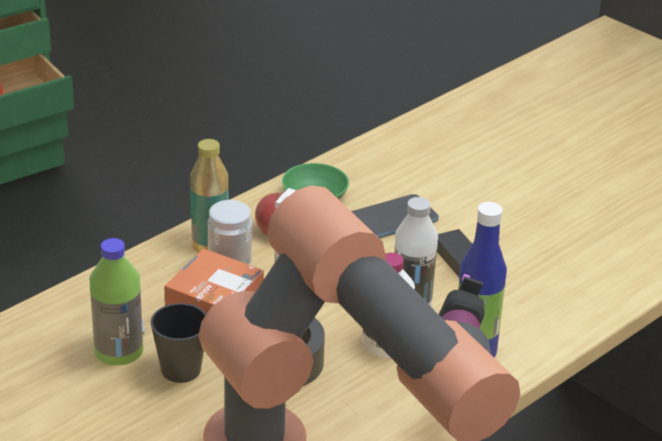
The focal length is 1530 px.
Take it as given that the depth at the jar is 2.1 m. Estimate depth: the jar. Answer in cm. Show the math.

Depth ≈ 210.0 cm, as given
So the depth is 210.0 cm.
